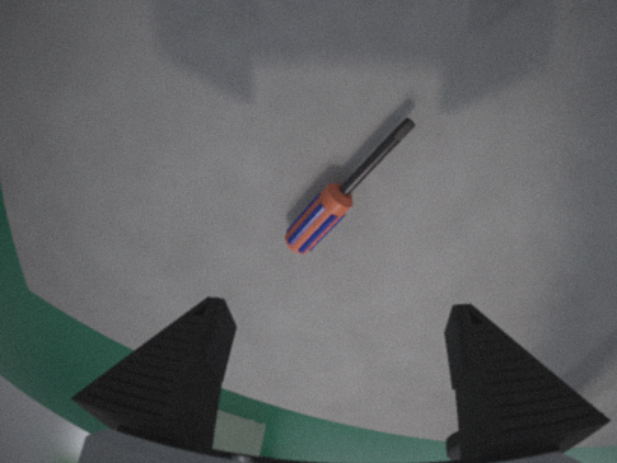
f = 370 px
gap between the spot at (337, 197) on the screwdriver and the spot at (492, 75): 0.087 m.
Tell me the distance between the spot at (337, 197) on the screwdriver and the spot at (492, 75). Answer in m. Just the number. 0.087
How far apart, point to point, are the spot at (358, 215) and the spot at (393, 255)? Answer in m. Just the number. 0.031
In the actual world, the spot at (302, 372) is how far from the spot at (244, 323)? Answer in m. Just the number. 0.066
